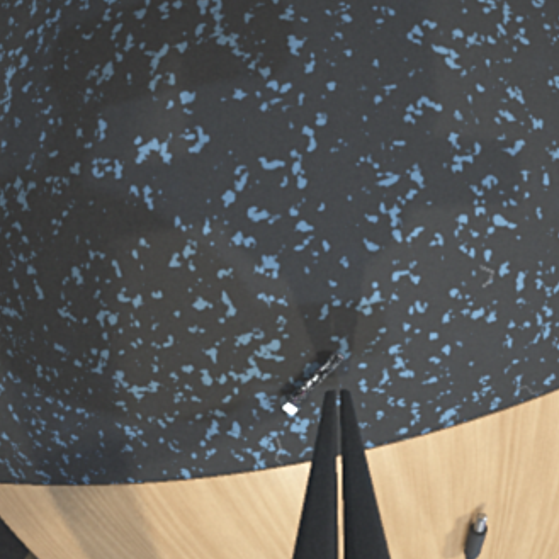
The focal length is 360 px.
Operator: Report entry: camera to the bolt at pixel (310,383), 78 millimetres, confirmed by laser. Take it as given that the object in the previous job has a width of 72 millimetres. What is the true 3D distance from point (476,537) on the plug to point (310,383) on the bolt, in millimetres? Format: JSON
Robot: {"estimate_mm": 87}
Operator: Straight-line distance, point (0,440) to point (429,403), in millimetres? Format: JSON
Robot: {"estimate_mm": 151}
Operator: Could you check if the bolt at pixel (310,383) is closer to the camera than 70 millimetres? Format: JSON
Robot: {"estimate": false}
